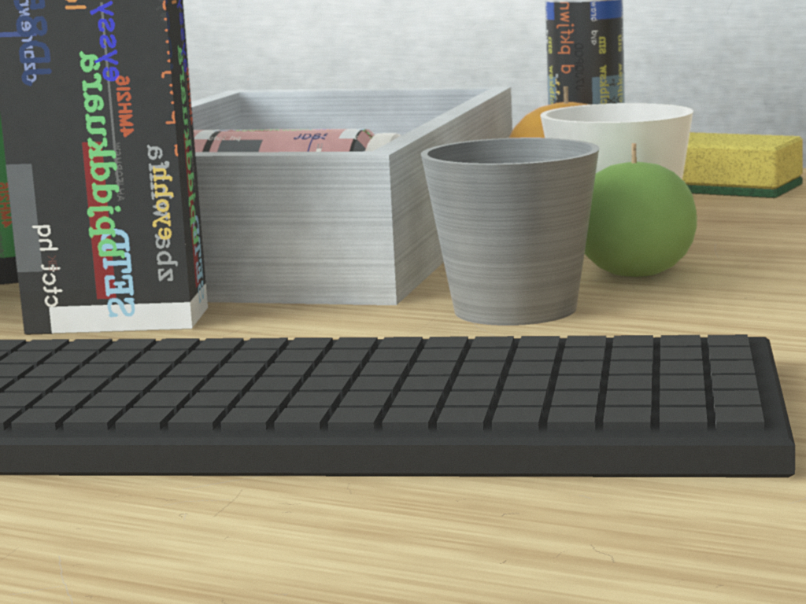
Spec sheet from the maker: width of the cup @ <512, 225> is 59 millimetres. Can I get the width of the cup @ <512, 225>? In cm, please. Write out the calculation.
True size = 5.9 cm (your figure)
There's nothing to calculate: the width is 5.9 cm.
